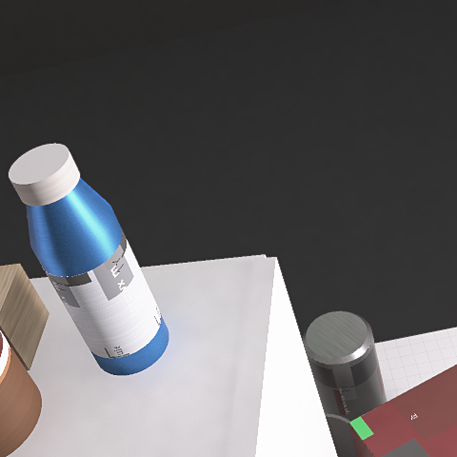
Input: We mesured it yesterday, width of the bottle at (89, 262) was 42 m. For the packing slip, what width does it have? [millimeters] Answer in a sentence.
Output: About 42 mm, going by the photo. Is 42 m a typo?
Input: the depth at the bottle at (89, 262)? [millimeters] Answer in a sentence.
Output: I'd say 363 mm.
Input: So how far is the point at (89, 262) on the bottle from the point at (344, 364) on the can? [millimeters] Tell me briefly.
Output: Approximately 419 mm.
